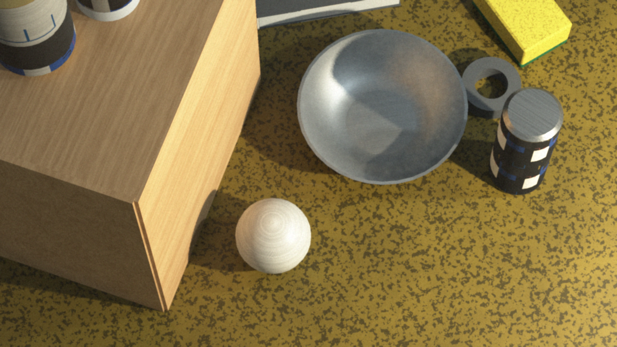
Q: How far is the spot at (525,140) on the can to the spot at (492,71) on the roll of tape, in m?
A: Around 0.17 meters.
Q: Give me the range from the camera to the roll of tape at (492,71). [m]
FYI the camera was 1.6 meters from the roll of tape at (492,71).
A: 1.6 meters.
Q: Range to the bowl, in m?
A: Around 1.6 meters.
